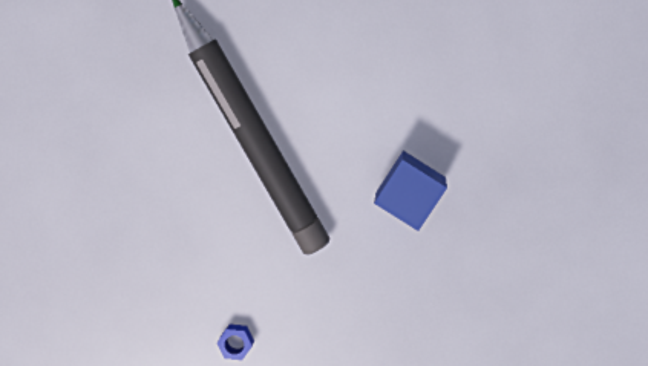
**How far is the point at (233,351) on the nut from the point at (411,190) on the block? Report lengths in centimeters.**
10.4 cm

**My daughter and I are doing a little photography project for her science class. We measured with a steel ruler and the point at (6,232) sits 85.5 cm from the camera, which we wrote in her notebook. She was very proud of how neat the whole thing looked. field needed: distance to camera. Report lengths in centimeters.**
85.5 cm

